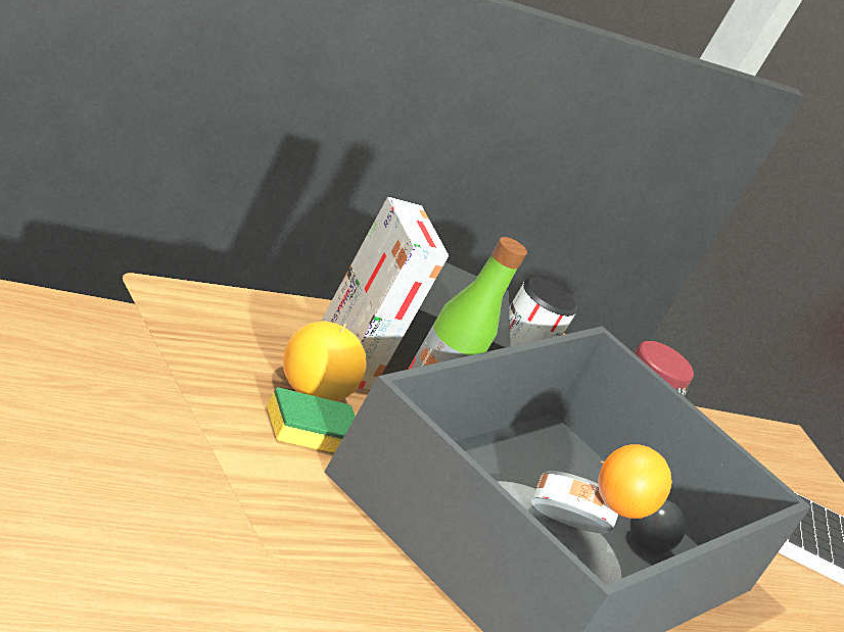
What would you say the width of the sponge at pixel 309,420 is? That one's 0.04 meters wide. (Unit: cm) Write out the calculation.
Actual size = 4.0 cm (as stated)
So the width is 4.0 cm.
